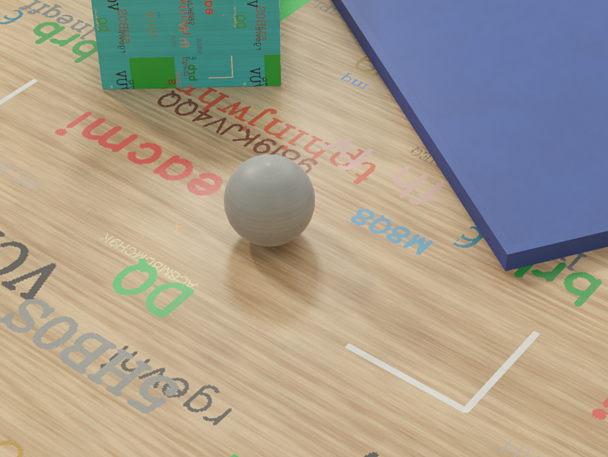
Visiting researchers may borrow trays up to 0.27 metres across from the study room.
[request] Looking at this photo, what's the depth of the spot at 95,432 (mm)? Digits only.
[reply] 574
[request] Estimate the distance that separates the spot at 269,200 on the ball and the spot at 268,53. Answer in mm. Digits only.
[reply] 138
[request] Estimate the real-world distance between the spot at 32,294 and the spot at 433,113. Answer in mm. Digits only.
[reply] 233
